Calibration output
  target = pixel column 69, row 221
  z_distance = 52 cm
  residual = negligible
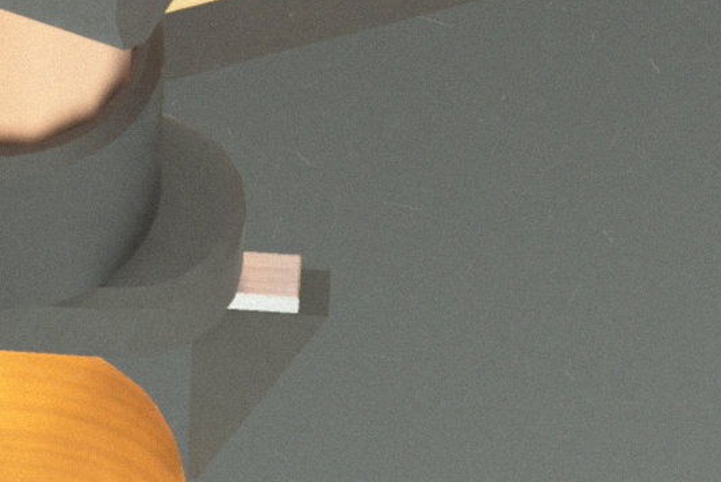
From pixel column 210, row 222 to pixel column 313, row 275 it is 3.4 cm.
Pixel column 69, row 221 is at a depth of 52 cm.
